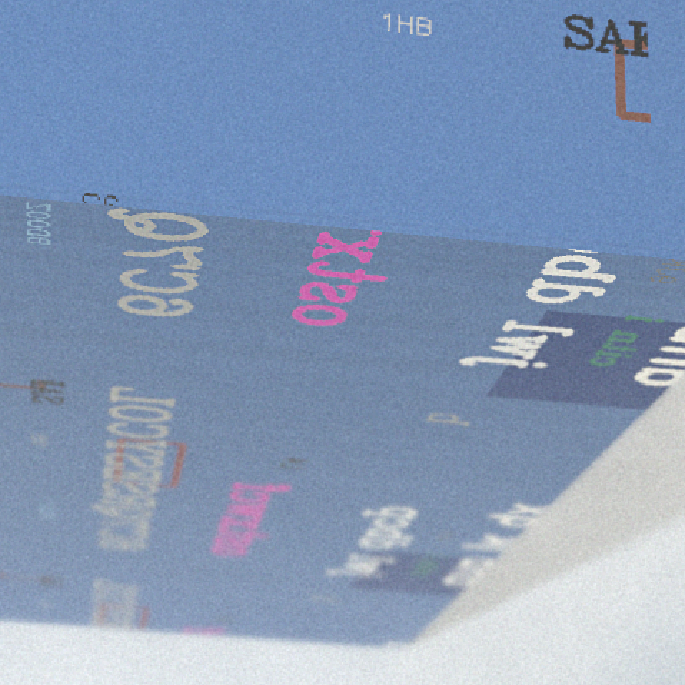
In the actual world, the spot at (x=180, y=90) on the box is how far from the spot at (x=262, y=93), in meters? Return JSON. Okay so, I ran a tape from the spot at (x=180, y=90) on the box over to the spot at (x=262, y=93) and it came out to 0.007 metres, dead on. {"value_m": 0.007}
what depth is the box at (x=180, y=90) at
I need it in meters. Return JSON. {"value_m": 0.144}
